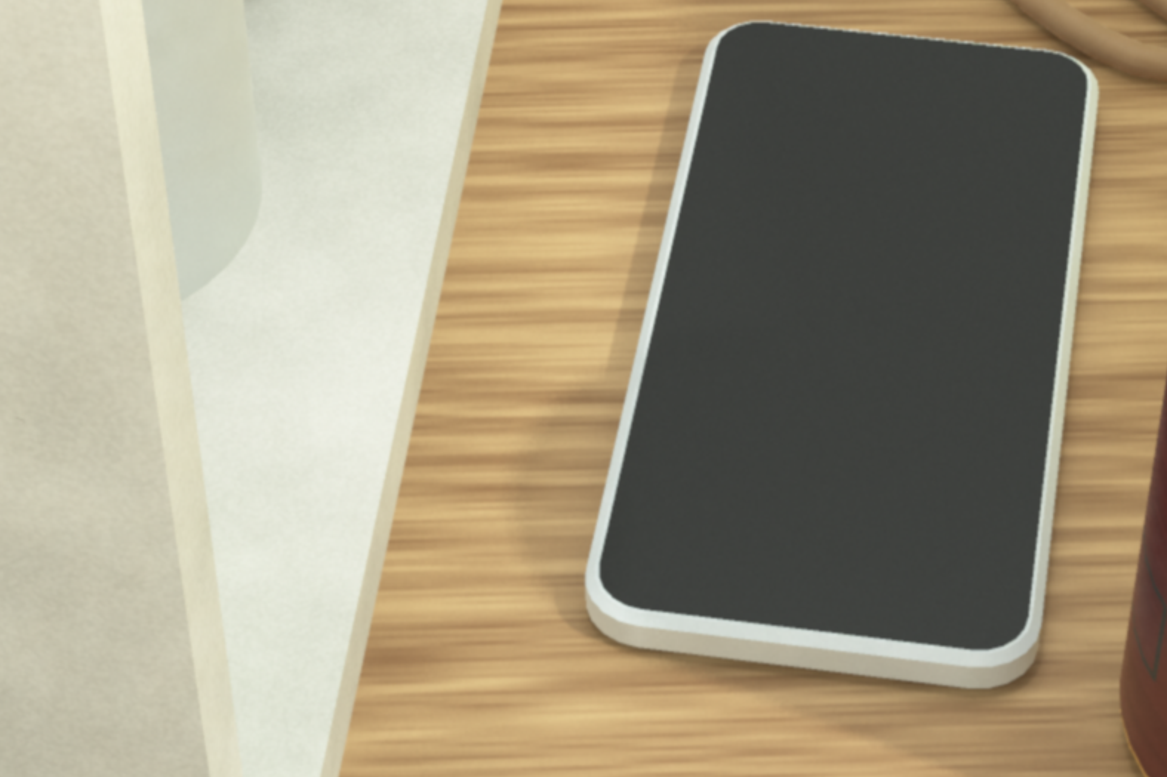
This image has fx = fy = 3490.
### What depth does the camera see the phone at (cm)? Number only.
57

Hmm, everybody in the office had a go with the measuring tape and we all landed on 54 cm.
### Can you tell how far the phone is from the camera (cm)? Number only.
54

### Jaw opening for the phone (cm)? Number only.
6.6

